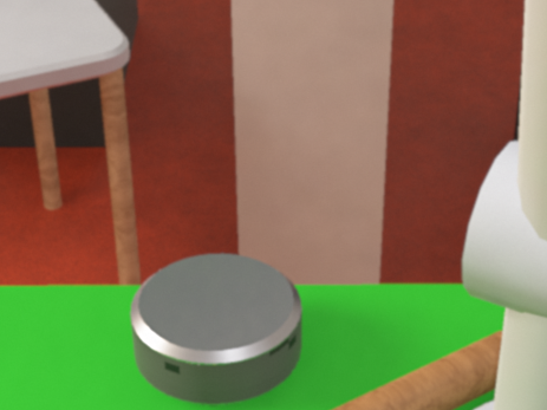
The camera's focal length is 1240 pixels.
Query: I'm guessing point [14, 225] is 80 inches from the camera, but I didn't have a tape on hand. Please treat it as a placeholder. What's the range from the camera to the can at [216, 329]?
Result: Somewhere near 23.6 inches.
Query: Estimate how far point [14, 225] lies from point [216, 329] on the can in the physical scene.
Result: 55.8 inches
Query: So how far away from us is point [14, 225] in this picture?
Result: Roughly 77.4 inches.
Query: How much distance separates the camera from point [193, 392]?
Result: Looks like 23.6 inches.
